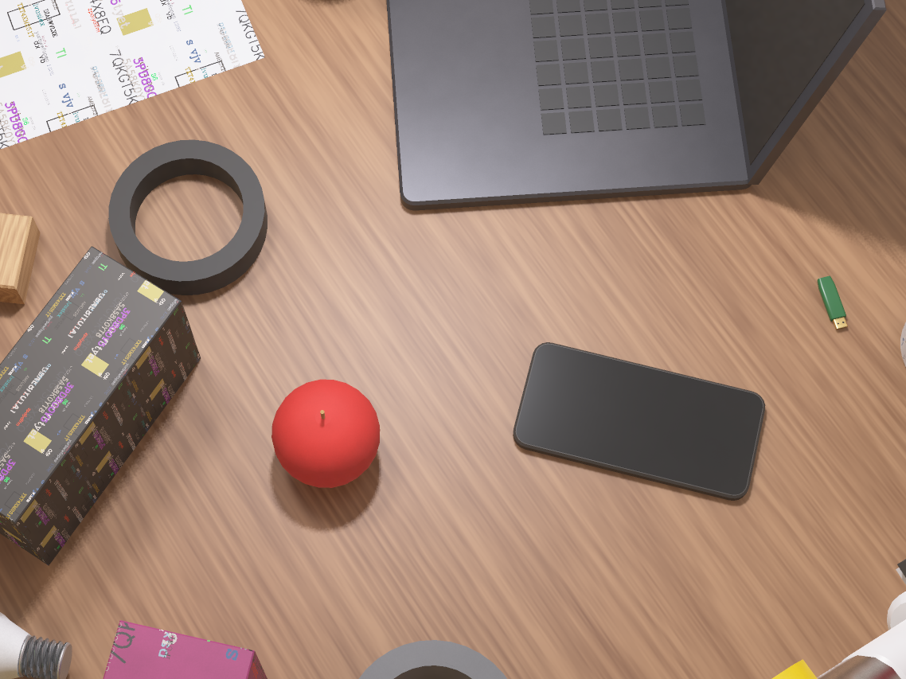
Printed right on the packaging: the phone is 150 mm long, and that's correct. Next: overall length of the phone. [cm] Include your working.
Physical size: about 15.0 cm (as stated)
Answer: 15.0 cm
